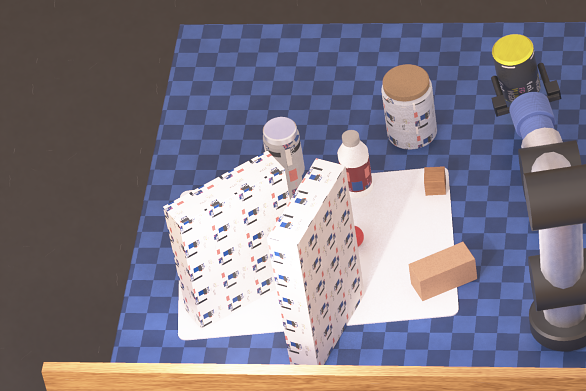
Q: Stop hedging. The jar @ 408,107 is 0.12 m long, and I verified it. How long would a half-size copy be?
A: That comes to 0.06 m.
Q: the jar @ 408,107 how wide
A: 0.07 m wide.
